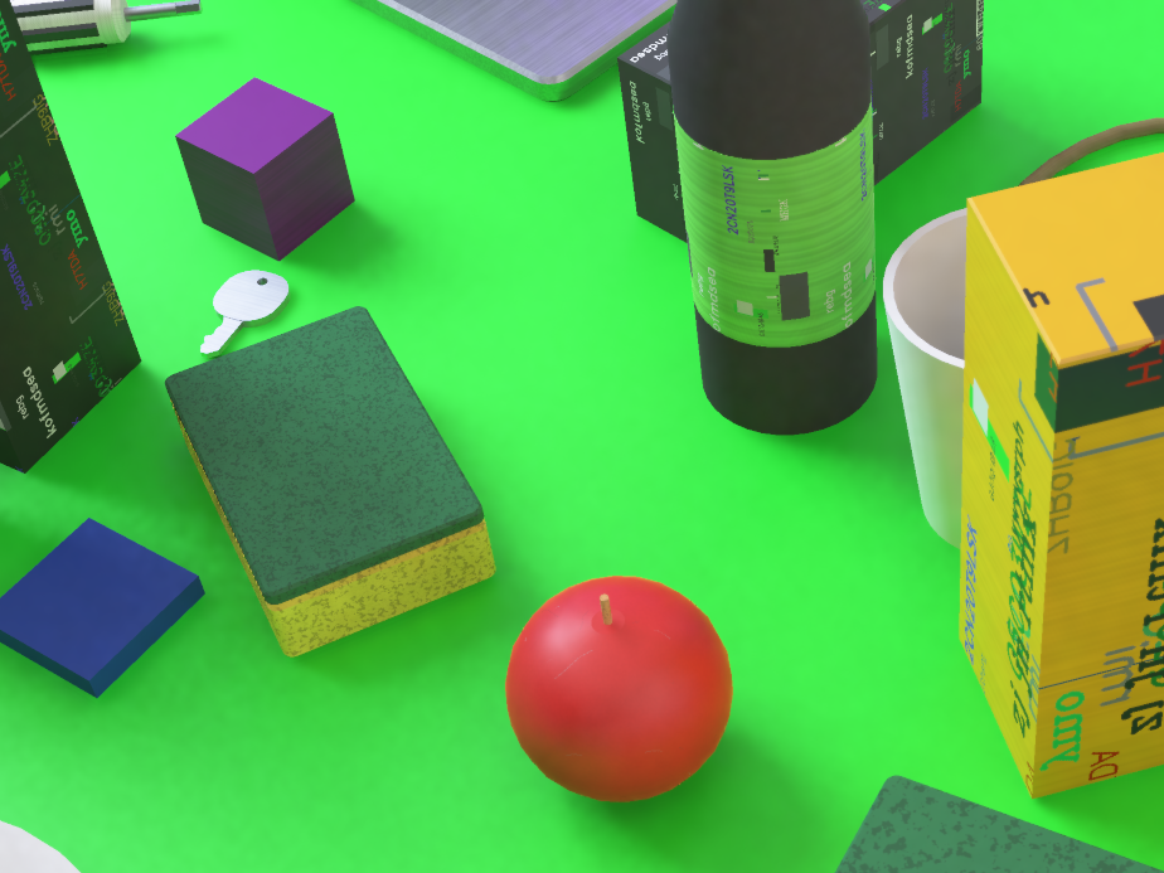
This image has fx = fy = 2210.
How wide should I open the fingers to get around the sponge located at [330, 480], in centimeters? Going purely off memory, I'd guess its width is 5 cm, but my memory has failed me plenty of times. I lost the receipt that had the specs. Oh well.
That'd be about 7.3 cm.
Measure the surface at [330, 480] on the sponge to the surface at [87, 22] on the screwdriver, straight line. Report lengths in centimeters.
Straight line: 31.3 cm.
